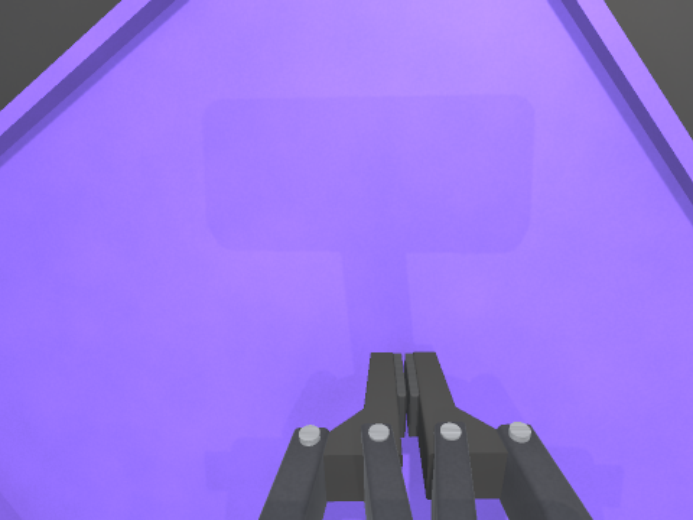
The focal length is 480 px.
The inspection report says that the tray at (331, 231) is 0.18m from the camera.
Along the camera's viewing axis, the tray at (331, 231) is 0.18m out.
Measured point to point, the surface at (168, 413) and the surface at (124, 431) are 0.02m apart.
